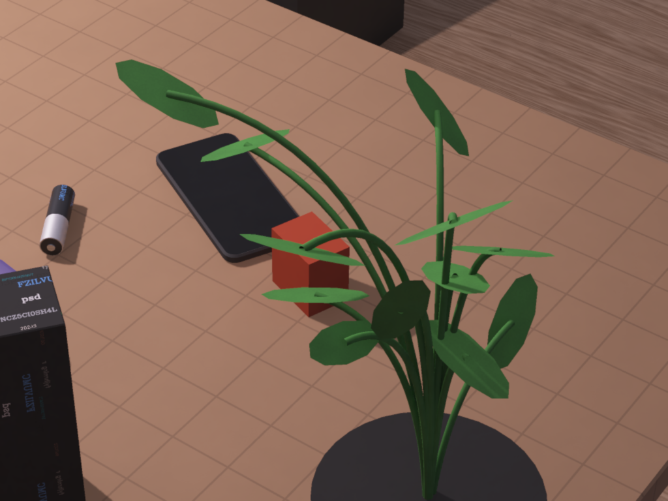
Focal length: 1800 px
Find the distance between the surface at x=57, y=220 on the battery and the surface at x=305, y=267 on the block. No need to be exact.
Close to 21 cm.
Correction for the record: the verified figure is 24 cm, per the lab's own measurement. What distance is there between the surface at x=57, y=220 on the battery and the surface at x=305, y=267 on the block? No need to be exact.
24 cm
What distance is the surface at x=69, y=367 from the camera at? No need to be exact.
Depth: 122 cm.
